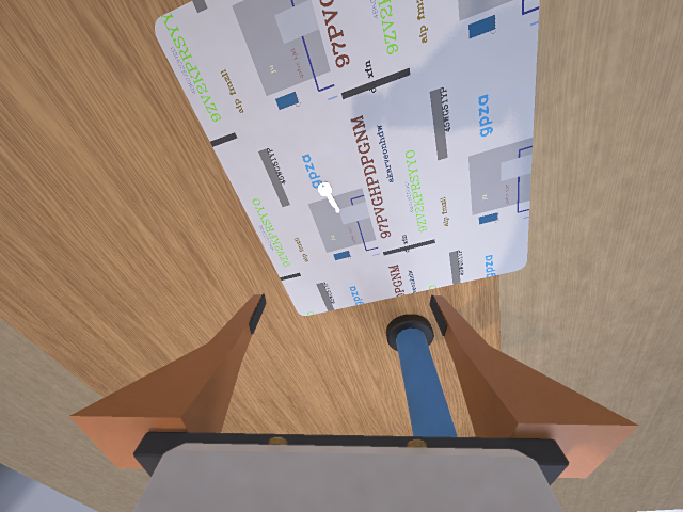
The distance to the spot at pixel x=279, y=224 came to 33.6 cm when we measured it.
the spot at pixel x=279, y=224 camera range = 33.6 cm.
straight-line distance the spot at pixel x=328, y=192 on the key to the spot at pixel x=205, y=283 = 23.8 cm.
